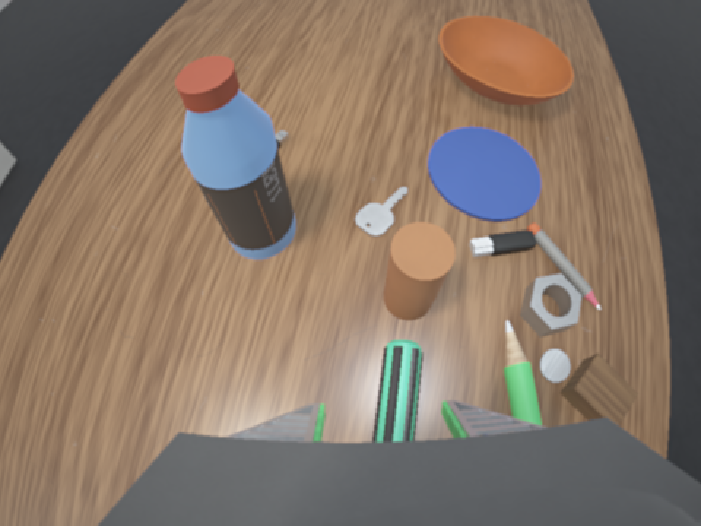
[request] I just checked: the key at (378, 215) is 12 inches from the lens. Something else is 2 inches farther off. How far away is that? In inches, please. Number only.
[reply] 14
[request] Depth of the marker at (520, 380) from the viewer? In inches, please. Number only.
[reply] 9.2
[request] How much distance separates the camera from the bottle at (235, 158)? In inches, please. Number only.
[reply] 7.8
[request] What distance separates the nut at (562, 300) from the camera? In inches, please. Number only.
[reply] 10.5
